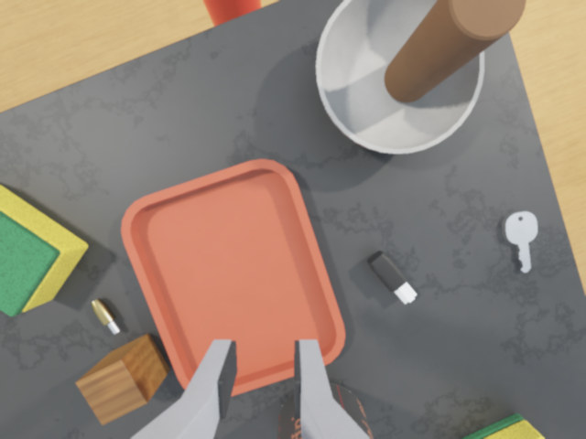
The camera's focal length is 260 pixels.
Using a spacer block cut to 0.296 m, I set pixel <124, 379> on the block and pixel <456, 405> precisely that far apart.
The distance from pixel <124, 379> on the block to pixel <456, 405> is 0.296 m.
